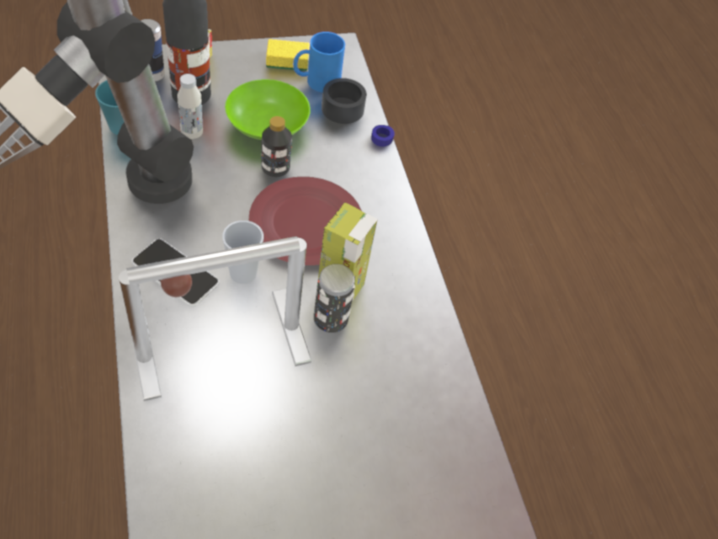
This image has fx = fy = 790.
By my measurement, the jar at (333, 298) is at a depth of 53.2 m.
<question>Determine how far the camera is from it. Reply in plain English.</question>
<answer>About 53.2 inches, going by the photo. Is 53.2 m a typo?</answer>
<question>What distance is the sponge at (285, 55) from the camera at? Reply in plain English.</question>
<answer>That's 72.3 inches.</answer>
